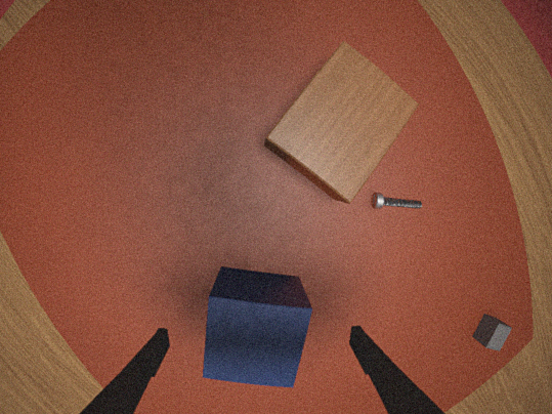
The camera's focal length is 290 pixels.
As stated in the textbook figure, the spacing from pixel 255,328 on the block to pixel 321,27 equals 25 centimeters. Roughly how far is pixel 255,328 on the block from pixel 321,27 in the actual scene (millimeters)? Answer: 250
